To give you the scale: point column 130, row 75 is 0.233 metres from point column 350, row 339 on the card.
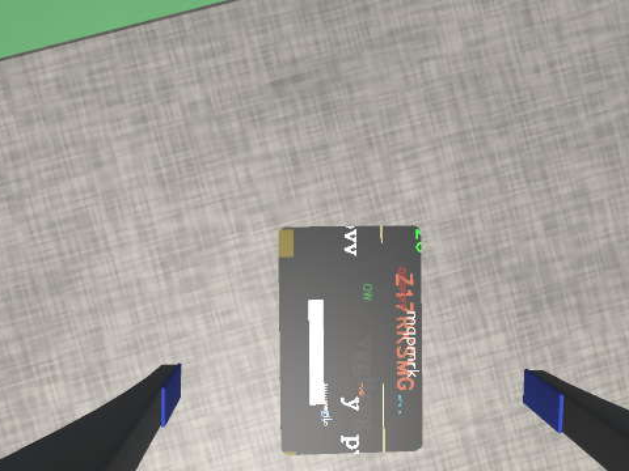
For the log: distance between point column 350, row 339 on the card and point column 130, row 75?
0.233 metres
